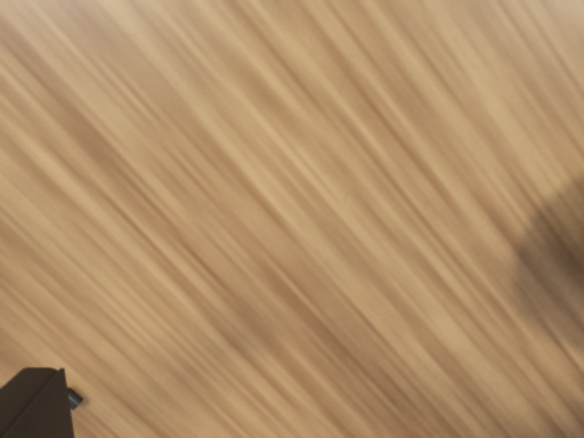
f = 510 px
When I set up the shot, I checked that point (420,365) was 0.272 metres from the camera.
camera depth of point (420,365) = 0.272 metres
